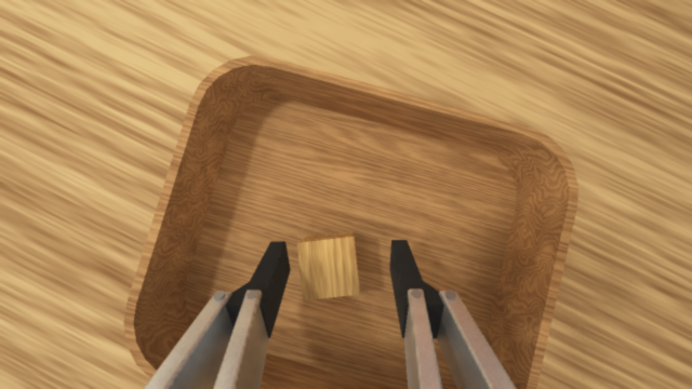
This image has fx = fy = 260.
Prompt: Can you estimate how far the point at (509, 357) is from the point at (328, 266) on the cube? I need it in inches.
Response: 4.8 in

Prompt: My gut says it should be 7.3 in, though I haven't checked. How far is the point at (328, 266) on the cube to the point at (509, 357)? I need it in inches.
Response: 4.8 in

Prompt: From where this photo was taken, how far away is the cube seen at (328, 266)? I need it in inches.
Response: 6 in

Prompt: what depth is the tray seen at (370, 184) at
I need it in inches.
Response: 7.5 in

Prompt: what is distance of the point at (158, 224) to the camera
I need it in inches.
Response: 5.7 in

